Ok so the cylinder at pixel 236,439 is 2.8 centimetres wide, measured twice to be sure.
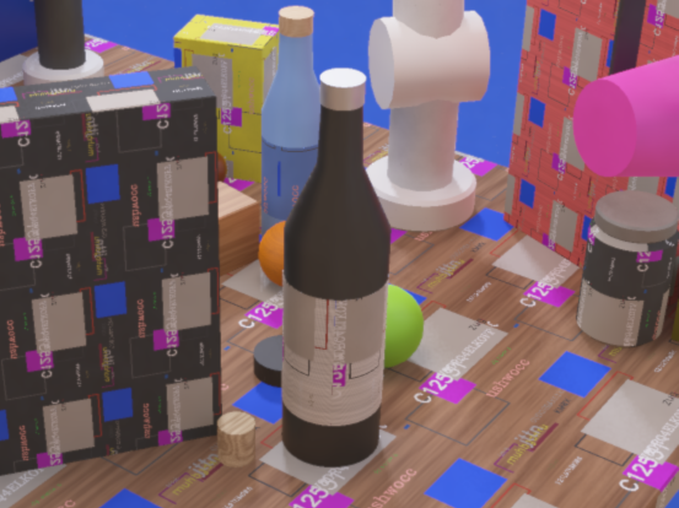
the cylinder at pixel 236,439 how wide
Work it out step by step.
Actual span = 2.8 cm (your figure)
No estimate is needed, so the answer is 2.8 cm.
